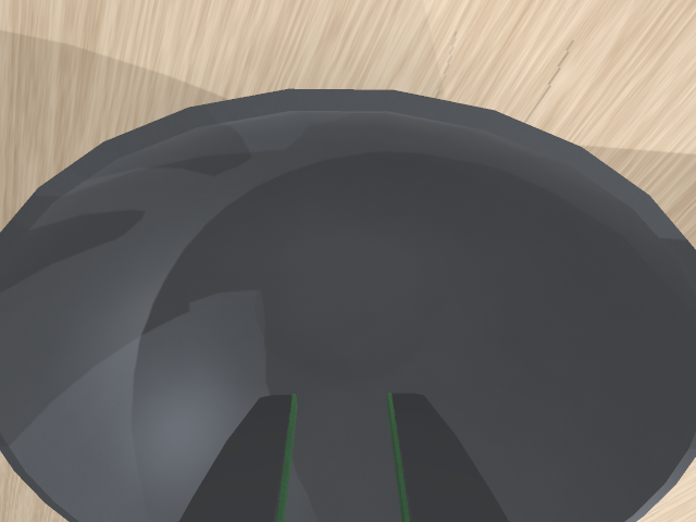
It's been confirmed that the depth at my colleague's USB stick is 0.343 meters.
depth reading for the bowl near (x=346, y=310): 0.152 meters
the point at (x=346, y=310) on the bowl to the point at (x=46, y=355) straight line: 0.092 meters
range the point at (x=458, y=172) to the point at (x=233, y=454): 0.086 meters
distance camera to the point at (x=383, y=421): 0.171 meters
